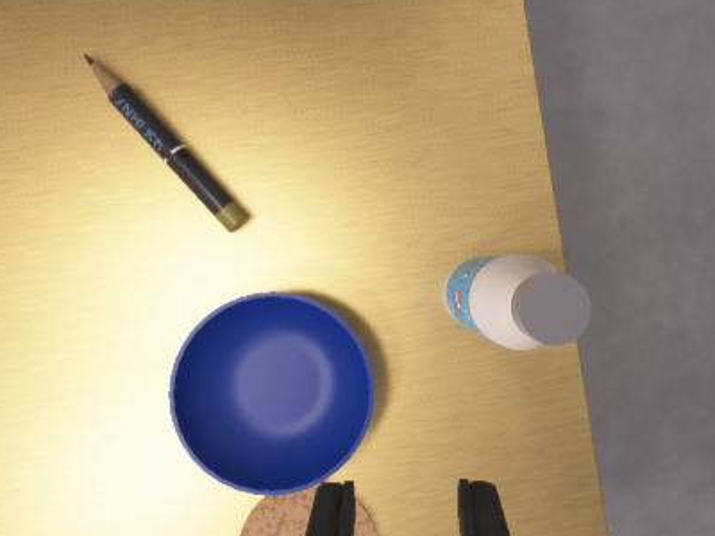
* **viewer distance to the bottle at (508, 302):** 249 millimetres
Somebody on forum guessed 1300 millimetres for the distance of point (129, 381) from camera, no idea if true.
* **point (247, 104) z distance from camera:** 381 millimetres
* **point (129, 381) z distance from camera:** 381 millimetres
